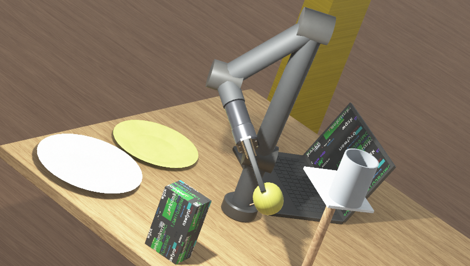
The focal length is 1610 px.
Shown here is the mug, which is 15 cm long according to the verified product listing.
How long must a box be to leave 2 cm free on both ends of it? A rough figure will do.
19 cm
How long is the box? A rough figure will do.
20 cm
